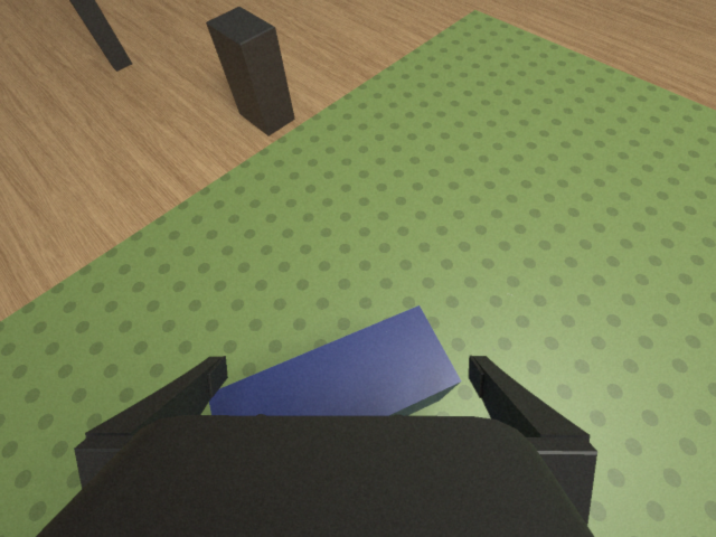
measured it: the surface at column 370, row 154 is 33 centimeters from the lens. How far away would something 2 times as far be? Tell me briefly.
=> That comes to 66 centimeters.
